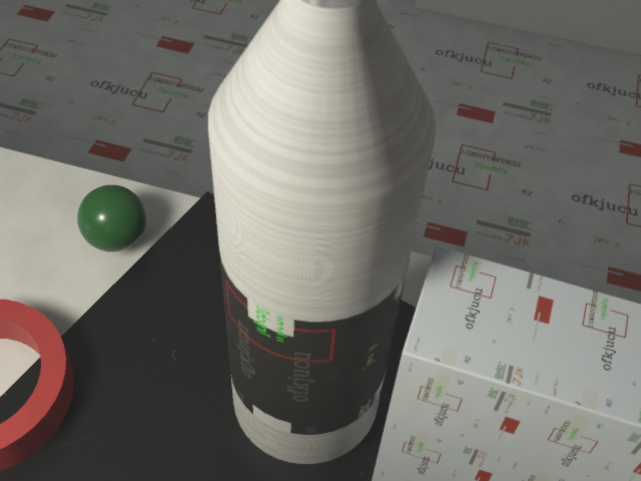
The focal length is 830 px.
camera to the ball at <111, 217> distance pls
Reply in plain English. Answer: The distance from the camera to the ball at <111, 217> is 536 mm.
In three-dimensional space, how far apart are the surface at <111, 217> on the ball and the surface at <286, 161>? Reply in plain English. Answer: The 3D distance between the surface at <111, 217> on the ball and the surface at <286, 161> comes to 274 mm.
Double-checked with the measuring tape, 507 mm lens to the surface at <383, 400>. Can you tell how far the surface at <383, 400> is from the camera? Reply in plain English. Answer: The range from the camera to the surface at <383, 400> is 507 mm.
